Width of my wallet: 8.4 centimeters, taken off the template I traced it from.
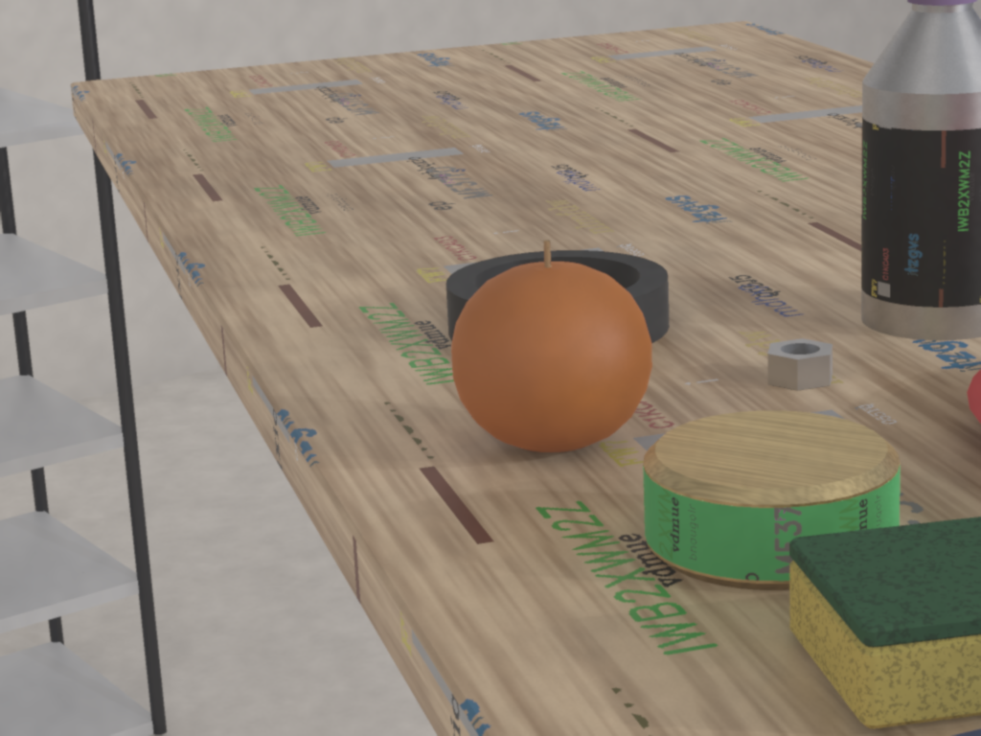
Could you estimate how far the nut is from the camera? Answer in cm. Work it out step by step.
True size ≈ 2.6 cm
Edge pixels: (767, 364), (832, 364)
Apparent size = 832 − 767 = 65 px
Focal length ≈ 2150 px
Distance = focal length × true size ÷ apparent size = 2150 × 2.6 ÷ 65 = 86.0 cm
